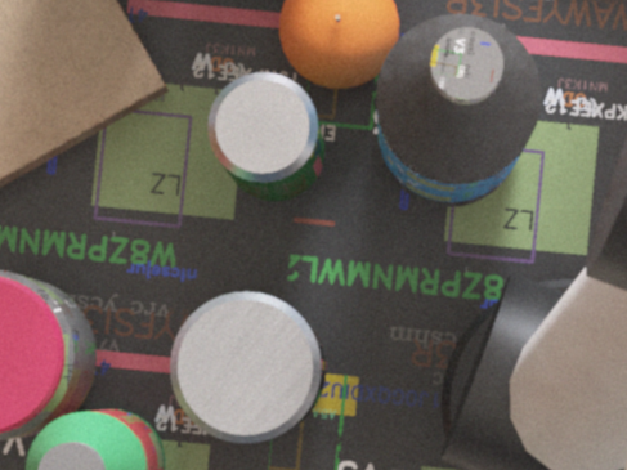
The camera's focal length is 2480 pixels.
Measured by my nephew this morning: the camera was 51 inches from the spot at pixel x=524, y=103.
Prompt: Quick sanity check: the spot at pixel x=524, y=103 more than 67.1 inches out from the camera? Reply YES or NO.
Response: NO

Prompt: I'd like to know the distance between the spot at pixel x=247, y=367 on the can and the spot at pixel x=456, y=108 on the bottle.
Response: Approximately 9.7 inches

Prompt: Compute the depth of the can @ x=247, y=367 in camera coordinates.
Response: Approximately 55.2 inches

